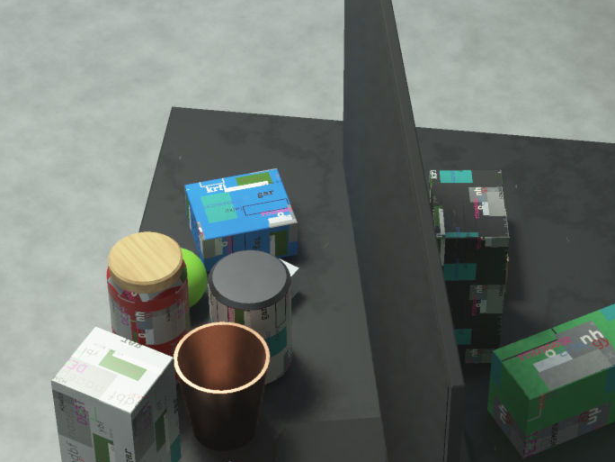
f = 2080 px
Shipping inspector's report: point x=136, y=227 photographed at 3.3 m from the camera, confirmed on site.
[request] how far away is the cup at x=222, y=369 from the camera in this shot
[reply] 1.85 m
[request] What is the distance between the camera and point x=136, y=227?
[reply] 3.3 m
